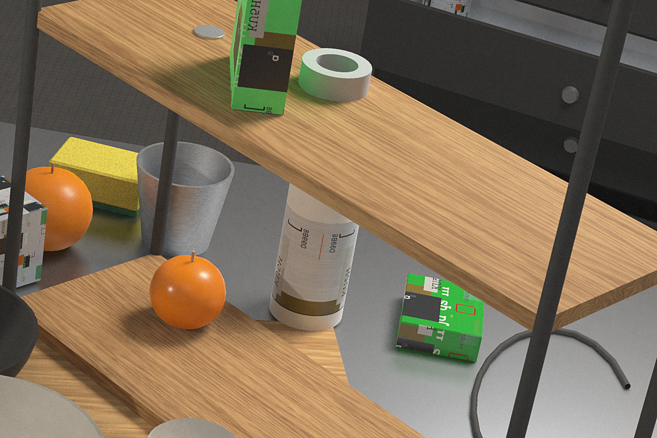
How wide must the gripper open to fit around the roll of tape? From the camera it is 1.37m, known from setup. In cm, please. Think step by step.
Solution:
Depth = 137.0 cm (as stated)
Edges: (300, 69), (369, 80)
Size in the image = sqrt((369 - 300)^2 + (80 - 69)^2) = 70 px
Focal length ≈ 1860 px
Real size = depth * size in the image / focal length = 137.0 * 70 / 1860 = 5.2 cm
